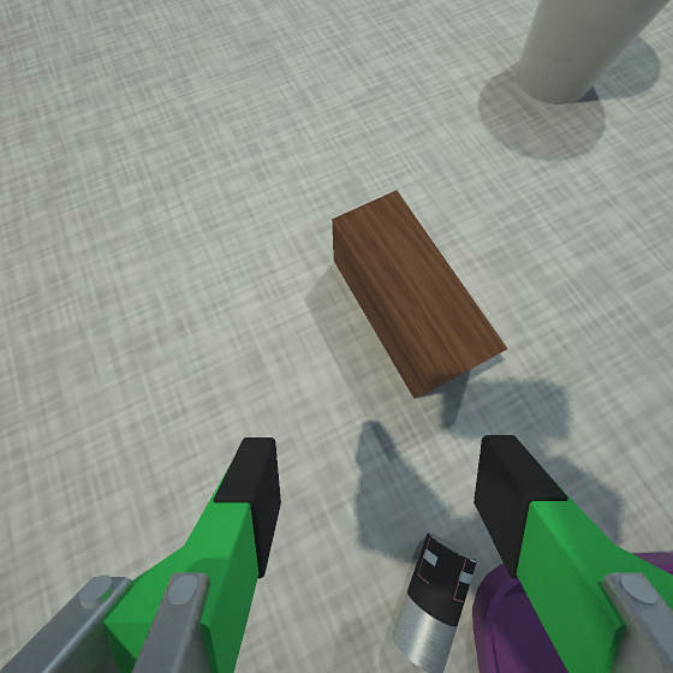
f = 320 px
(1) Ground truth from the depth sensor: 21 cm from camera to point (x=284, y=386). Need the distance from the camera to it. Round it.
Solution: The distance from the camera to point (x=284, y=386) is 21 cm.
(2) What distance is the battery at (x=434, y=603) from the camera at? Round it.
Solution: The distance from the camera to the battery at (x=434, y=603) is 15 cm.
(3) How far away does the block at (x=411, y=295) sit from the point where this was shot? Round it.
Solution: The scene depth at the block at (x=411, y=295) is 18 cm.
